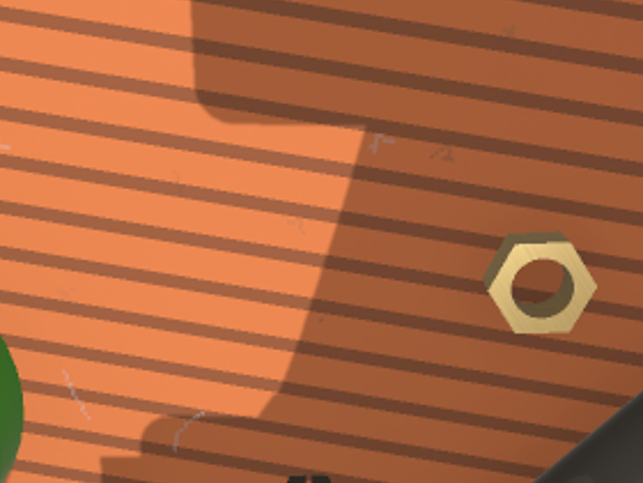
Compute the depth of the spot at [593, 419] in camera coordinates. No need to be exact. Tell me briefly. About 17 centimetres from the camera.
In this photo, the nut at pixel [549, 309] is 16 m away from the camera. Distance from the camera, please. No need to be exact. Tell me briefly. That 16 m doesn't fit this picture. I'd estimate 16 centimetres.
